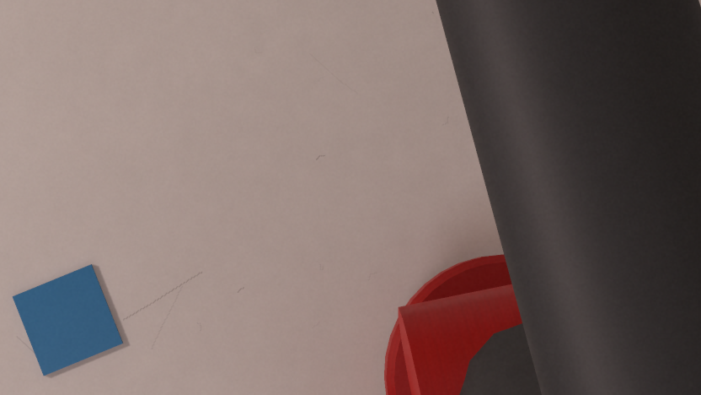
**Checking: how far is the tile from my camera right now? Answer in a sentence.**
In camera coordinates, the tile has a depth of 111.8 cm.

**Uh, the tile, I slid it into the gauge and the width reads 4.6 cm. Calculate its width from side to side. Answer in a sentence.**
For the tile, the width is 4.6 cm.

